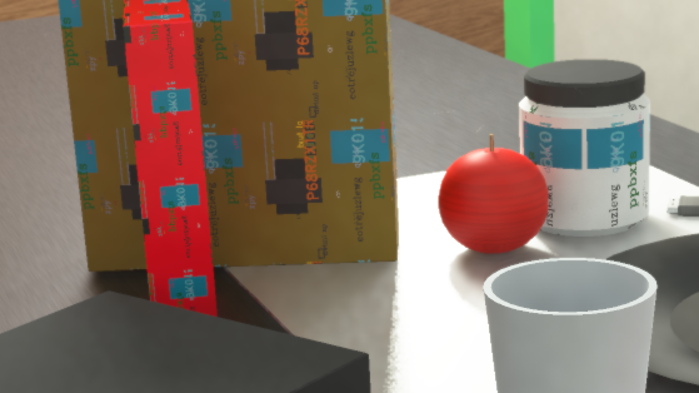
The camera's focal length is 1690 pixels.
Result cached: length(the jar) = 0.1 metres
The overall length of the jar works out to 0.1 metres.
